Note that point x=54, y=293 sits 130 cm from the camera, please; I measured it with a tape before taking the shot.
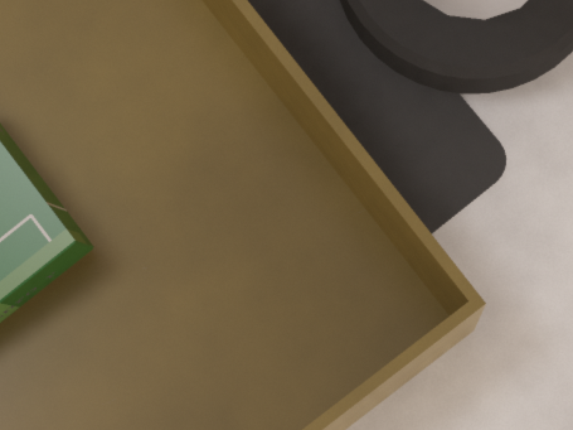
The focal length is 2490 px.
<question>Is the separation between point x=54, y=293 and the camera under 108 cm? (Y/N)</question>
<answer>N</answer>
